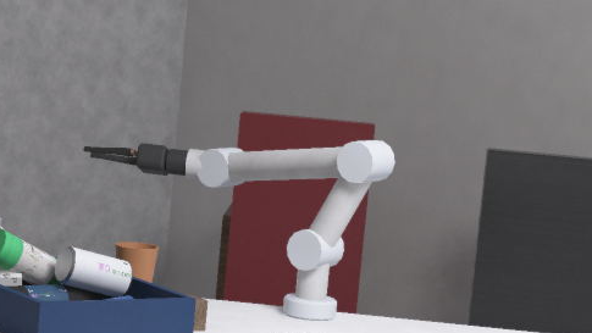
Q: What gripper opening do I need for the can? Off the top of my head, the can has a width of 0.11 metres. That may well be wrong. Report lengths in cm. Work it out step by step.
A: Distance from the camera ≈ 347.6 cm
Edge pixels: (89, 290), (98, 254)
Apparent span = √((98 - 89)² + (290 - 254)²) = 37 px
Focal length ≈ 2020 px
True span = distance from the camera × apparent span / focal length = 347.6 × 37 / 2020 = 6.4 cm
